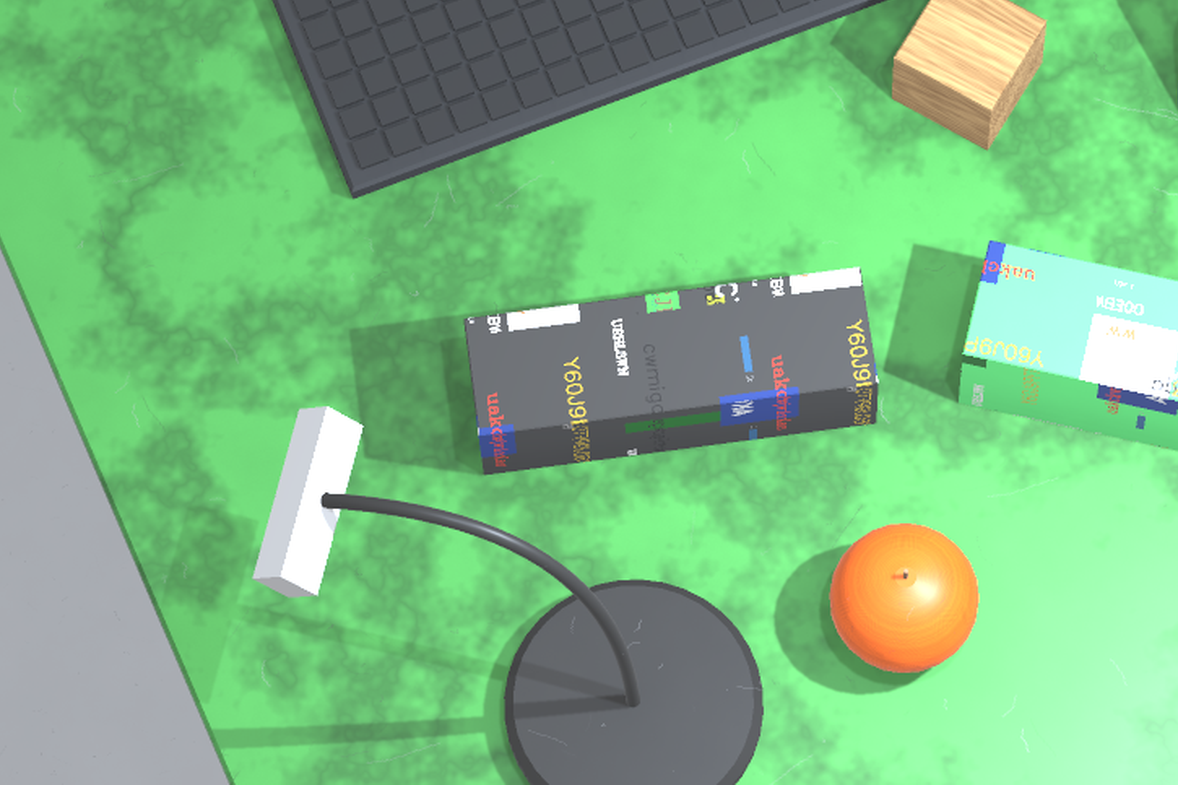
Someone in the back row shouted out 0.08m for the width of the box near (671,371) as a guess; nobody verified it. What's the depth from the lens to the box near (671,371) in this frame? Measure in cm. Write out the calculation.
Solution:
Real size ≈ 8.4 cm
Edges: (663, 294), (683, 447)
Size in pixels = √((683 − 663)² + (447 − 294)²) = 154 px
Focal length ≈ 5900 px
Depth = focal length × real size ÷ size in pixels = 5900 × 8.4 ÷ 154 = 321.8 cm
